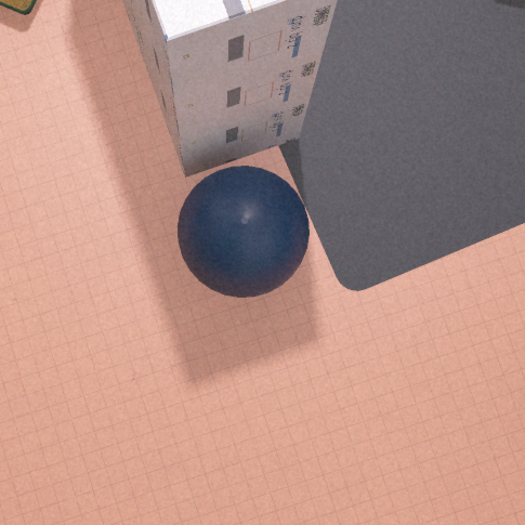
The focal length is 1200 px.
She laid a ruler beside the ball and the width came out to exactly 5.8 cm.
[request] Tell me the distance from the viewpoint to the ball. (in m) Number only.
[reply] 0.518
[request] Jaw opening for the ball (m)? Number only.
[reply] 0.058
